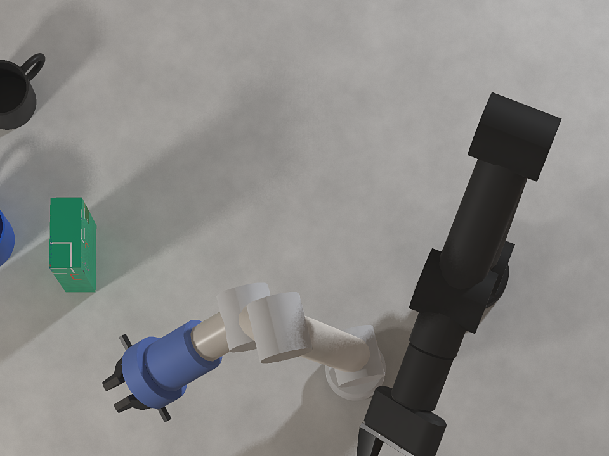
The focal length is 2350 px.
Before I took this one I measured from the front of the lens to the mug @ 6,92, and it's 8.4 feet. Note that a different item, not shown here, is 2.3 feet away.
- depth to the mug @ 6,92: 8.4 feet.
